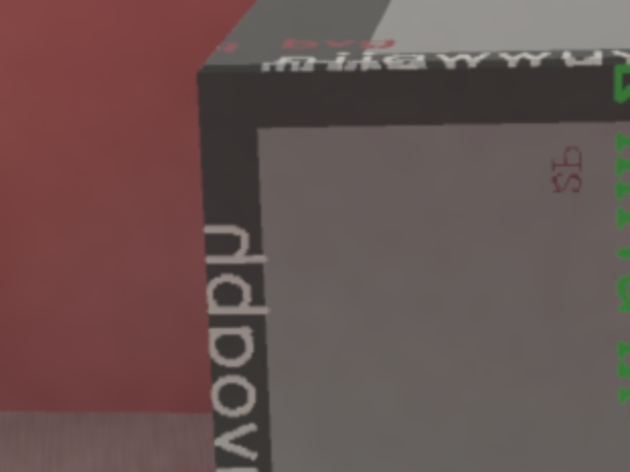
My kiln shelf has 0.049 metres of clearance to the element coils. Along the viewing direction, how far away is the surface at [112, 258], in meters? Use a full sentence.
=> Seen from the camera, the surface at [112, 258] lies at a depth of 0.451 metres.
